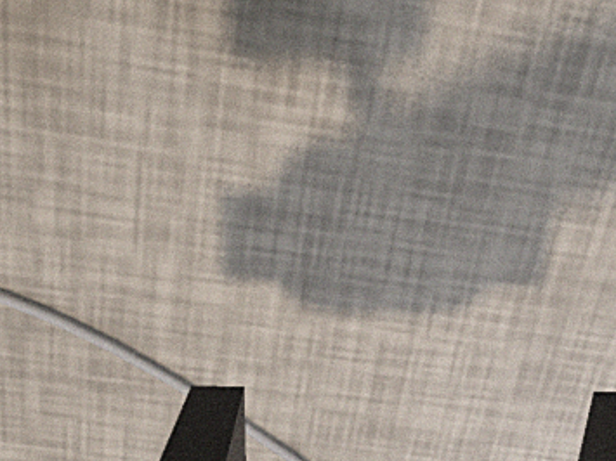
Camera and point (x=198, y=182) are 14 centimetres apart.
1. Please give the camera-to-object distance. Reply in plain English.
It's 14 centimetres.
